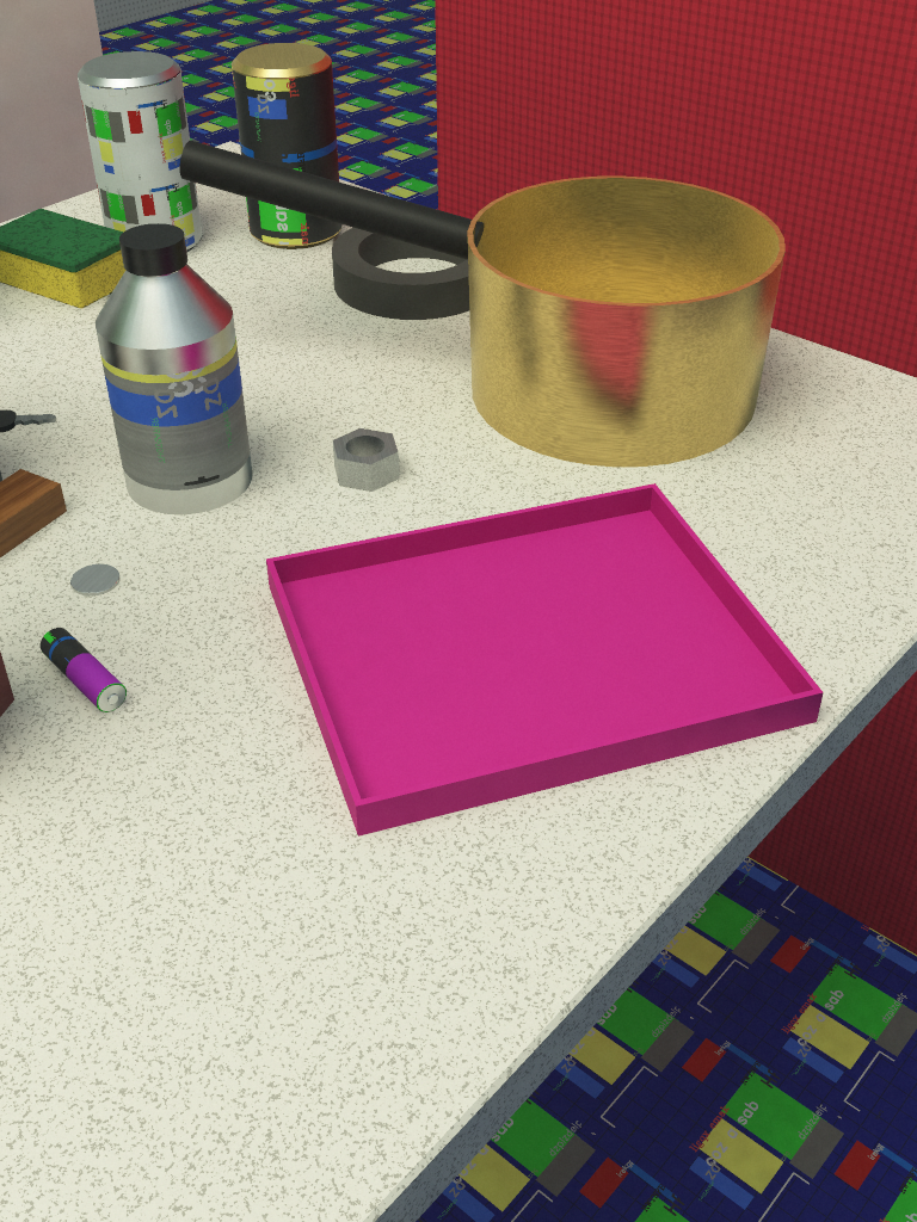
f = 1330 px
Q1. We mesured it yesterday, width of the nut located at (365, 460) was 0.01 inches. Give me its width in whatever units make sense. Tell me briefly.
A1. I think there's been a mix-up: it looks like 1.3 inches, not 0.01 inches.

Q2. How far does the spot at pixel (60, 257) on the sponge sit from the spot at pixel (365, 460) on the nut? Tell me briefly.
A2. Around 11.9 inches, point to point.

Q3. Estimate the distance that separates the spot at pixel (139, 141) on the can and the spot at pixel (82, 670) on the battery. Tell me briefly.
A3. My estimate is 17.6 inches.

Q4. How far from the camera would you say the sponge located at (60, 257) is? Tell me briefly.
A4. 33.5 inches or so.

